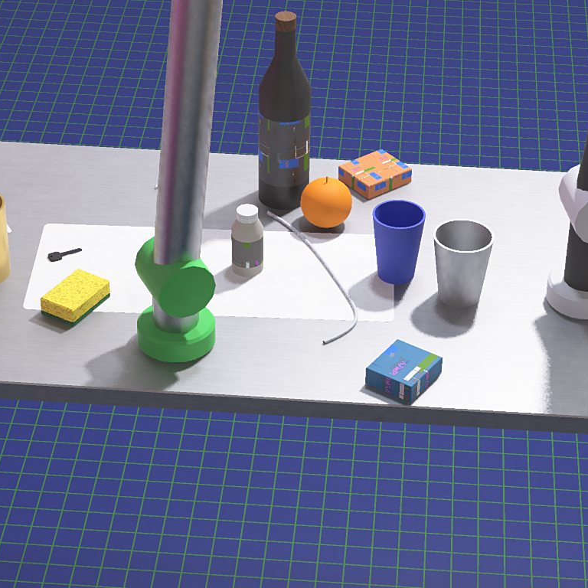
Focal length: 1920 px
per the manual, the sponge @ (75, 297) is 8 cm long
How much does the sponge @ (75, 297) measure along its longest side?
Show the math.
Physical size: about 8.0 cm (as stated)
No estimate is needed, so the answer is 8.0 cm.
